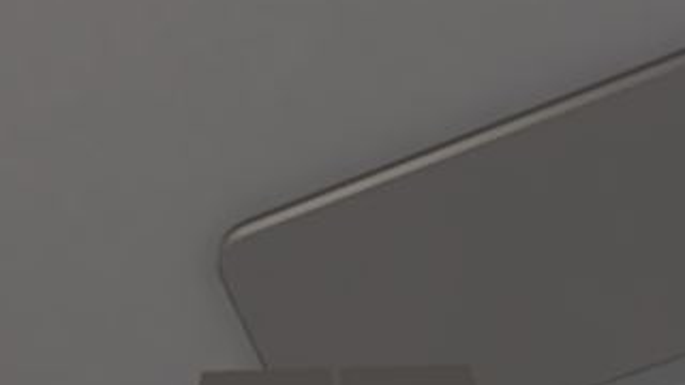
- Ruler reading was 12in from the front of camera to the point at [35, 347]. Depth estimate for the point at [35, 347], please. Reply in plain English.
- The depth is 12in.
